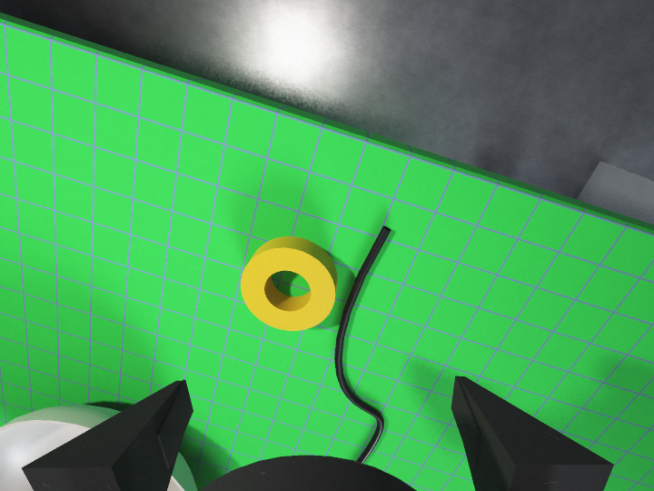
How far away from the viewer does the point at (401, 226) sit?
248mm or so.
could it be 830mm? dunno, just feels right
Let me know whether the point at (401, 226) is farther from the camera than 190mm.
yep
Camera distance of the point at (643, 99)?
It's roughly 823mm from the lens.
